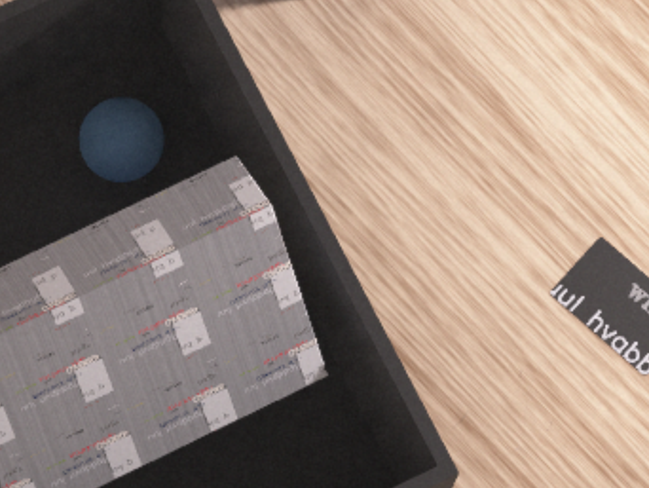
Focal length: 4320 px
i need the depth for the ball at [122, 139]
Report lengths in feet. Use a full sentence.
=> The ball at [122, 139] is at a depth of 9.4 feet.
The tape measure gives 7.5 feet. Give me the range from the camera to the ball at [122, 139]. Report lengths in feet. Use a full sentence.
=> Measured from the camera, the ball at [122, 139] is 7.5 feet away.
